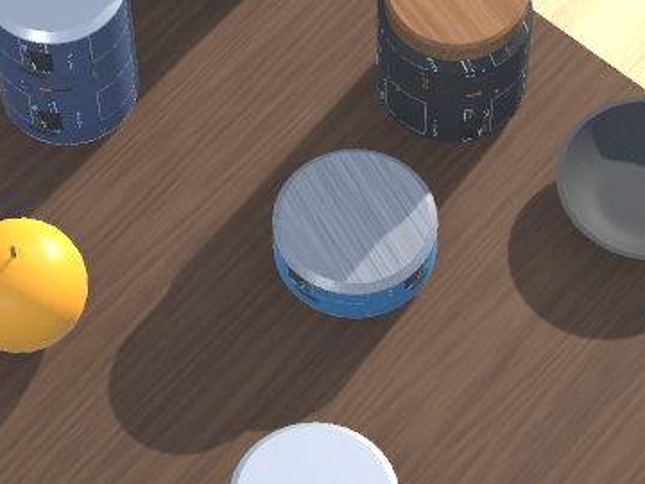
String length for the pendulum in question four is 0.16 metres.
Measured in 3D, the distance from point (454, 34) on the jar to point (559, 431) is 0.21 metres.
